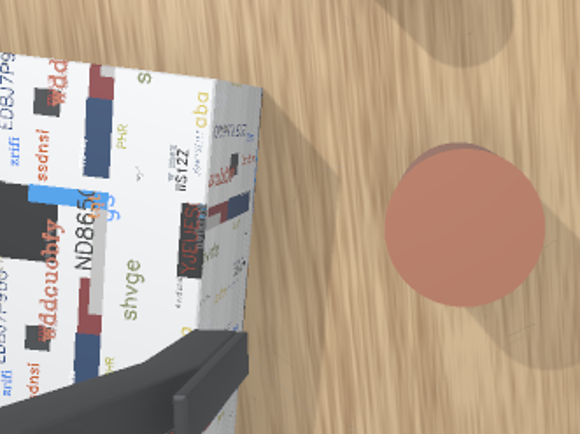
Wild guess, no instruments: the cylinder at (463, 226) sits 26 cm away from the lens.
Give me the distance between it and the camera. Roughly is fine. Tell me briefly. Somewhere near 20 cm.
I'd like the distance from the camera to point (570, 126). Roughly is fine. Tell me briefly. It's about 24 cm away.
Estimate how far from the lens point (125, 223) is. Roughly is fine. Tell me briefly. Maybe 23 cm.
